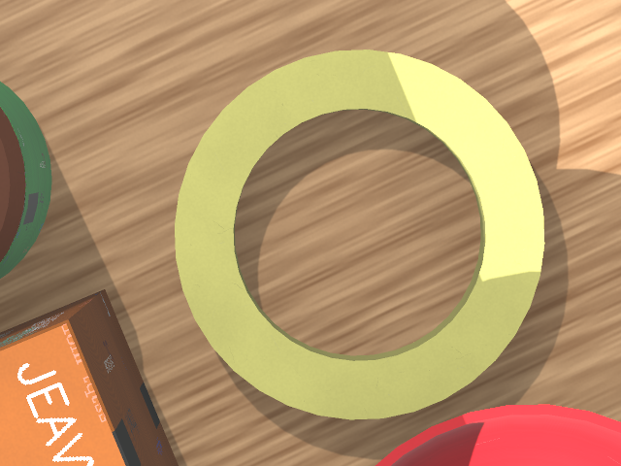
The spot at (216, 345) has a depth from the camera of 99.1 centimetres.
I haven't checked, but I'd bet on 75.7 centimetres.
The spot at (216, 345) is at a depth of 99.1 centimetres.
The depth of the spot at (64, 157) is 101.3 centimetres.
